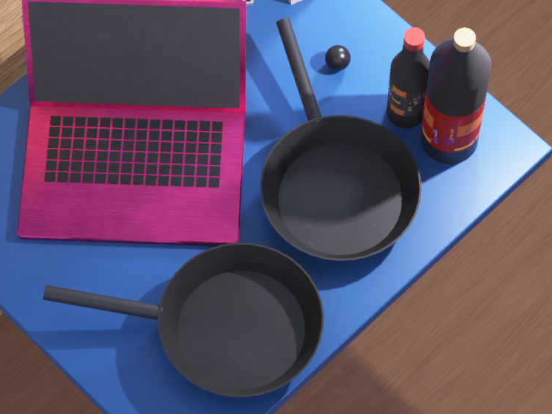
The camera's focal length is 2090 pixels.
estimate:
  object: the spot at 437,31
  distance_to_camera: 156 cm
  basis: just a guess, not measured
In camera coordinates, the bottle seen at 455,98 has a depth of 298 cm.
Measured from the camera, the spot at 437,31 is 429 cm away.
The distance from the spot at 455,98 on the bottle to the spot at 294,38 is 33 cm.
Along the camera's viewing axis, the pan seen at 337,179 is 316 cm out.
